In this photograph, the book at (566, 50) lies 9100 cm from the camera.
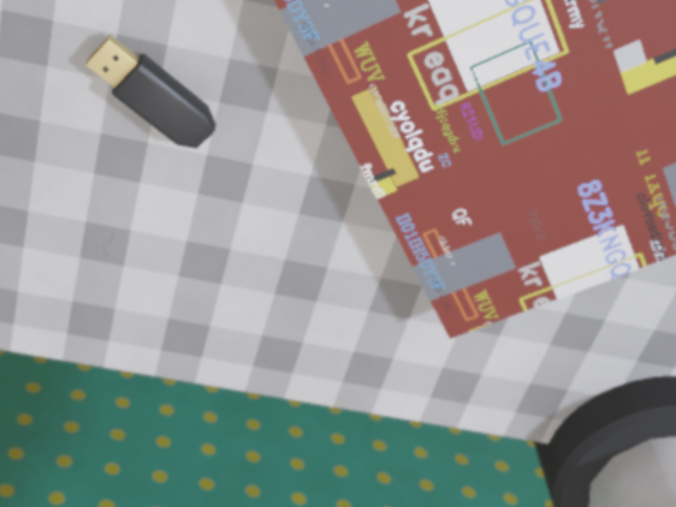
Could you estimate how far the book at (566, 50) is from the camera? 9100 cm can't be right. It looks like about 32.5 cm.
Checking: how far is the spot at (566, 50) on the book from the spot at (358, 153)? 7.2 cm or so.
